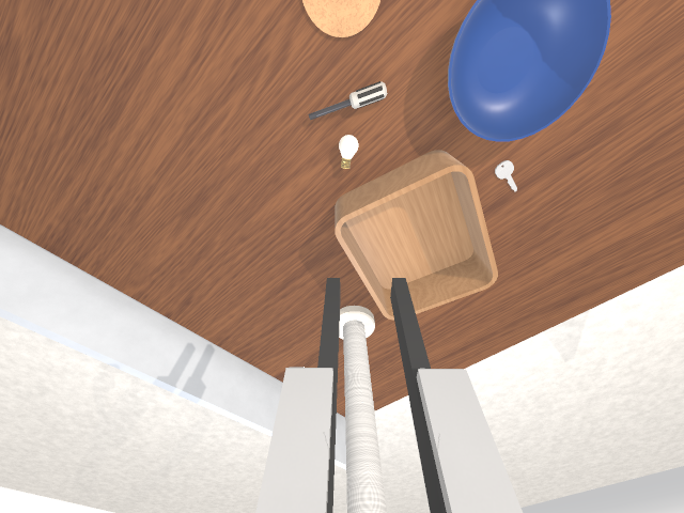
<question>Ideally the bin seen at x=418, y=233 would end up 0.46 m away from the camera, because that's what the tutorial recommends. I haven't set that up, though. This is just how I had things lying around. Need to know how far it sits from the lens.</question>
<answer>0.49 m</answer>
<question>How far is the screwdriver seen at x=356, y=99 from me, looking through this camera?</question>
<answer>0.36 m</answer>
